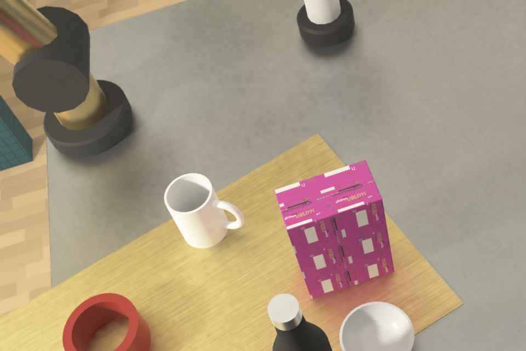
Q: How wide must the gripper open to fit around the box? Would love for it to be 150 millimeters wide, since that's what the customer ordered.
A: 110 millimeters
